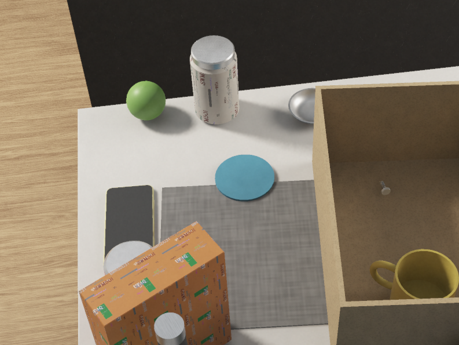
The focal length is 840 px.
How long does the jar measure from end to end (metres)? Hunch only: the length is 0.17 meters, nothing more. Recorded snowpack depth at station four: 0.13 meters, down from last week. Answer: 0.152 meters
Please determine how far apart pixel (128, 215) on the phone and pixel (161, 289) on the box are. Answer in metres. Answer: 0.346 meters
